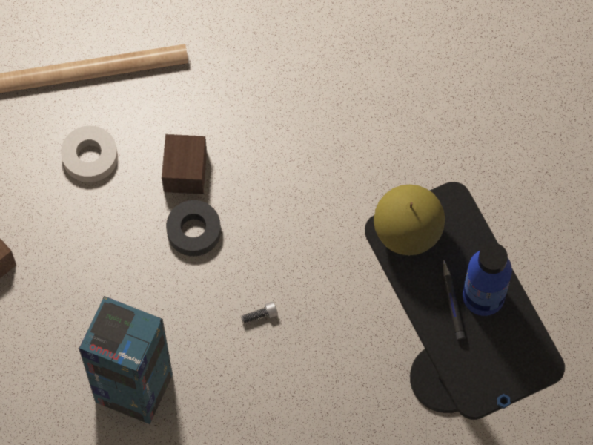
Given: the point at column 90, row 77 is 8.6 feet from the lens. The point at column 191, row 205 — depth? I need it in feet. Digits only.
8.4
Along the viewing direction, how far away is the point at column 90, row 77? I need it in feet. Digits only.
8.6
